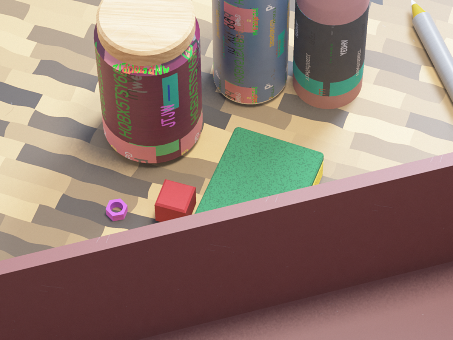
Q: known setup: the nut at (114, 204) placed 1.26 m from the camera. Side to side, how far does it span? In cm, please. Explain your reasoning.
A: Distance = 126.0 cm (your figure)
Opposite edges: (106, 211), (127, 208)
Size in the image = √((127 − 106)² + (211 − 208)²) = 21 px
Focal length ≈ 1860 px
Actual size = distance × size in the image / focal length = 126.0 × 21 / 1860 = 1.4 cm
